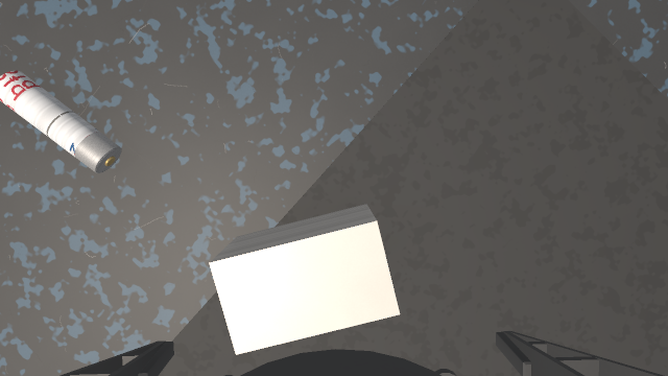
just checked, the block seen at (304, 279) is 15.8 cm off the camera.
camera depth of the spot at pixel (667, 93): 19.8 cm.
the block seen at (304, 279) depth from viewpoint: 15.8 cm.
